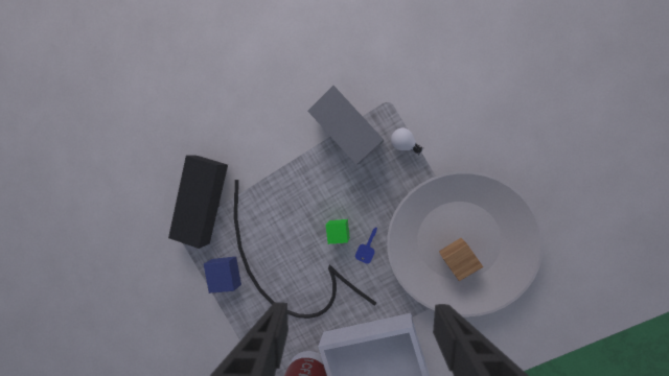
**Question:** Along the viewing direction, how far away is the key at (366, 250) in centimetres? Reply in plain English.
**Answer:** The key at (366, 250) sits about 41.8 cm away.

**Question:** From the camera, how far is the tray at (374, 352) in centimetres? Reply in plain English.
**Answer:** It's about 42.8 cm away.

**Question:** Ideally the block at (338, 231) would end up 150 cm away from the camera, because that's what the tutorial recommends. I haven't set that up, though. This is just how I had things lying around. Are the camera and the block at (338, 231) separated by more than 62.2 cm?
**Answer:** nope

